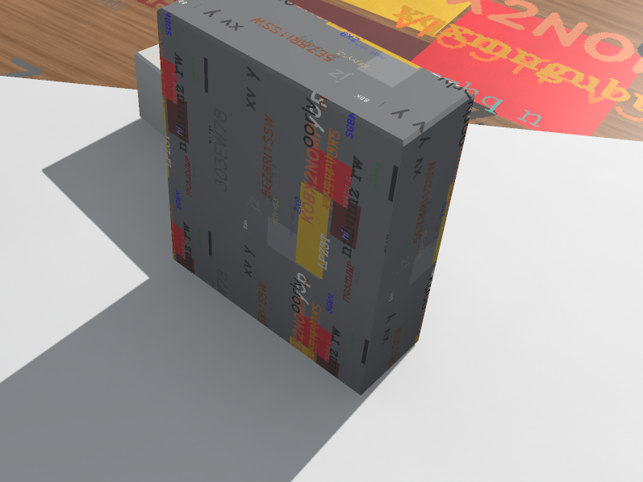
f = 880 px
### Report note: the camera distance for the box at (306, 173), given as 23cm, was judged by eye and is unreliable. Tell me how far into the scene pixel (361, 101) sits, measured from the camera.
Approximately 18.3cm.

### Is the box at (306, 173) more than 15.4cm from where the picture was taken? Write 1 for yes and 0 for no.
1

